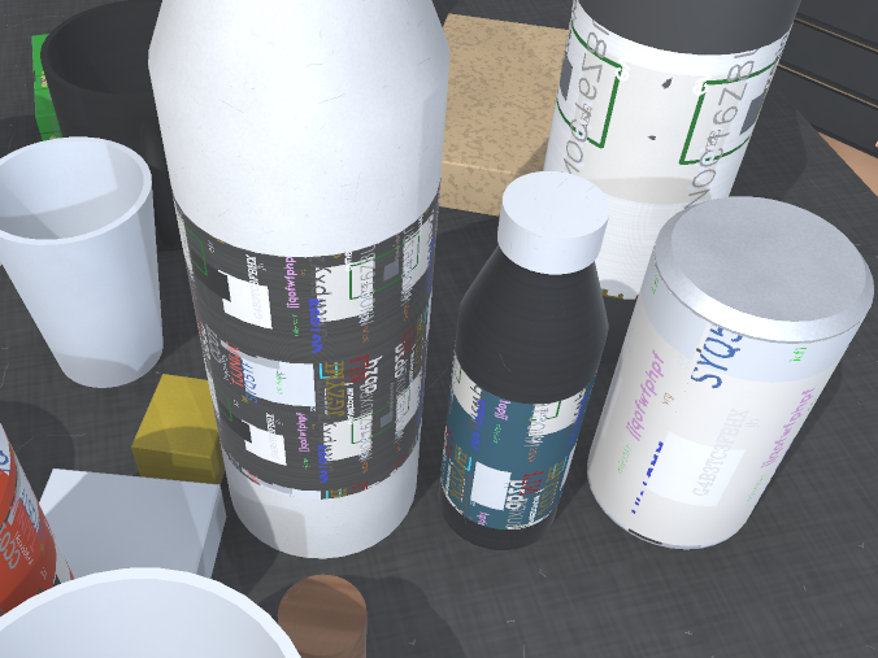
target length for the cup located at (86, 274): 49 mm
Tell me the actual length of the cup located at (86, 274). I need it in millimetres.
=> 100
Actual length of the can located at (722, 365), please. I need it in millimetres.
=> 131
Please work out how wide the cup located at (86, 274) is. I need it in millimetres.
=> 59
